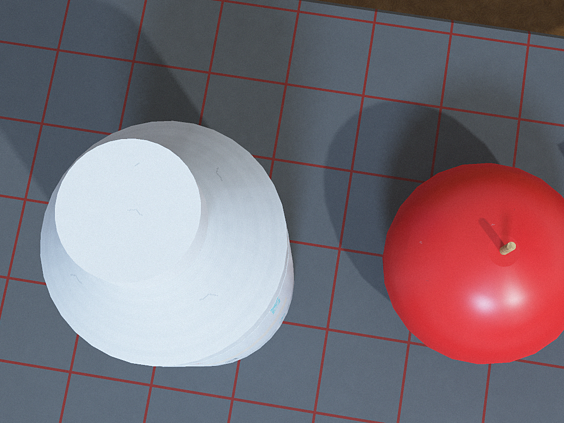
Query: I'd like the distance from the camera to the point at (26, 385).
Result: 31.3 centimetres
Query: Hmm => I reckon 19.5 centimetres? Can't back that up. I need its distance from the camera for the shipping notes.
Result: 31.3 centimetres
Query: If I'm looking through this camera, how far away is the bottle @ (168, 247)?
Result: 17.5 centimetres
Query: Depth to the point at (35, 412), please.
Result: 31.1 centimetres
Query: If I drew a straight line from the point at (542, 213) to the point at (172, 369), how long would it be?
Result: 14.1 centimetres
